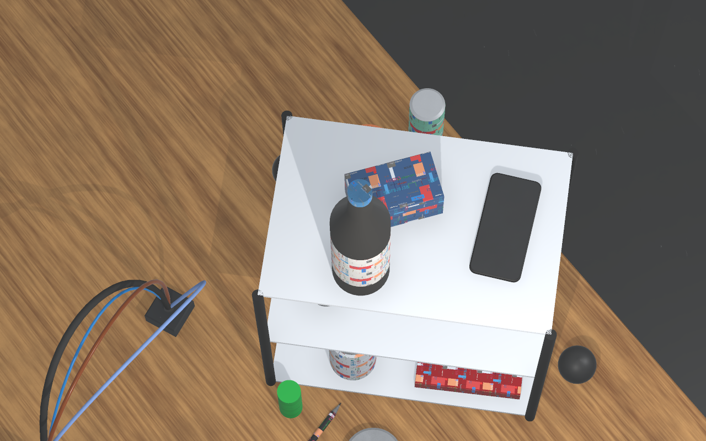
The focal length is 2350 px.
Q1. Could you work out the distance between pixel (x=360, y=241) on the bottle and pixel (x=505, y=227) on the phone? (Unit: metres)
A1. Around 0.28 meters.

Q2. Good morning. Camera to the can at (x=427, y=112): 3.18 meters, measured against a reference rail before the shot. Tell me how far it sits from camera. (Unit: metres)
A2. 3.18 meters.

